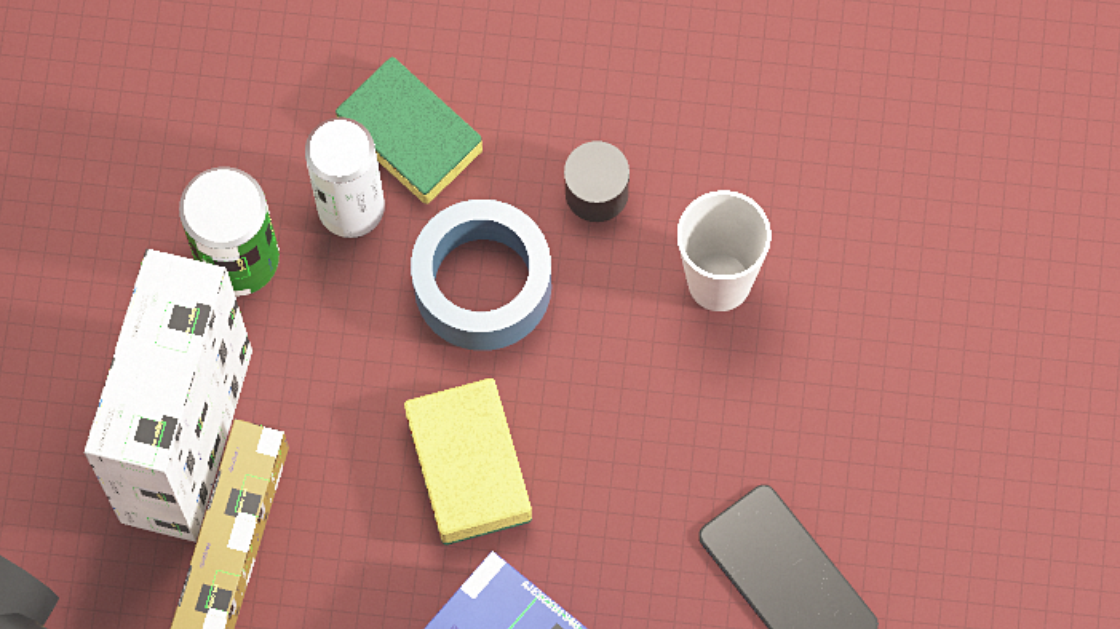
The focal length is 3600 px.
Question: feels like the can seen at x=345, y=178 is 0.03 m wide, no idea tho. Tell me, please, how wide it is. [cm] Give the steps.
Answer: Distance from the camera ≈ 273.7 cm
Endpoints: (311, 185), (377, 170)
Span in the image = √((377 - 311)² + (185 - 170)²) = 68 px
True span = distance from the camera · span in the image / focal length = 273.7 · 68 / 3600 = 5.2 cm
